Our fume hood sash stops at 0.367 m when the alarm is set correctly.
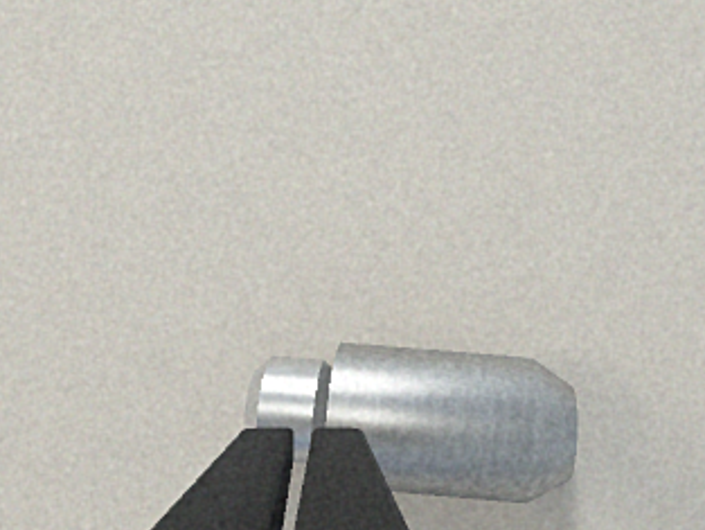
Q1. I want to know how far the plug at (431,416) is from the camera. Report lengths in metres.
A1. Roughly 0.138 m from the viewpoint.

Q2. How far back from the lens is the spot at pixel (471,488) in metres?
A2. Somewhere near 0.14 m.

